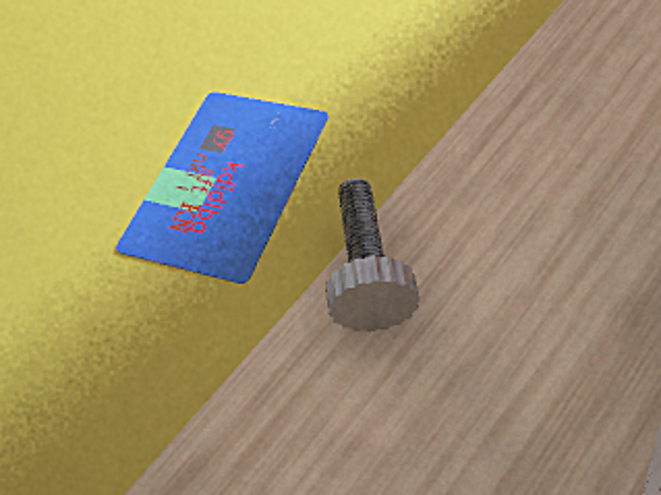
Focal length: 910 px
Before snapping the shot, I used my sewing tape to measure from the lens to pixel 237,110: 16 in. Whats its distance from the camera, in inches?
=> 16 in
